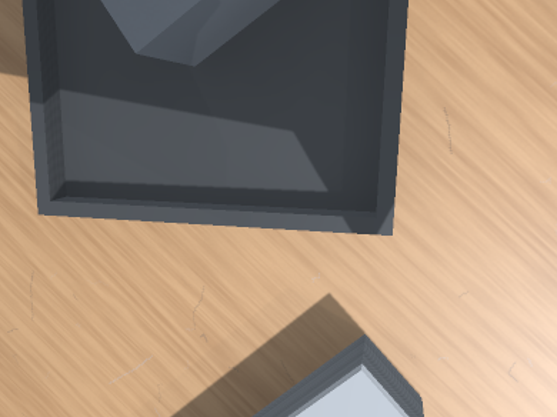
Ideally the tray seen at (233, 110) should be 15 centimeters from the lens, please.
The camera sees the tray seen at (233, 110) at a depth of 16 centimeters.
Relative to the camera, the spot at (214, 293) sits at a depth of 17 centimeters.
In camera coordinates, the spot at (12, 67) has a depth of 17 centimeters.
